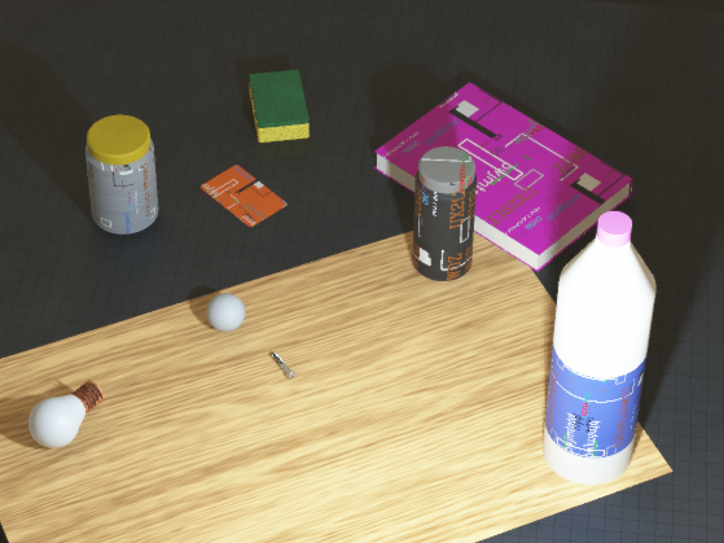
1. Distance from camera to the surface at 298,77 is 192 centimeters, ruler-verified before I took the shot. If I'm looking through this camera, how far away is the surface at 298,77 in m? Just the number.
1.92
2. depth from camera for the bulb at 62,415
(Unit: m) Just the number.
1.64
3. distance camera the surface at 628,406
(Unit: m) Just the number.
1.59
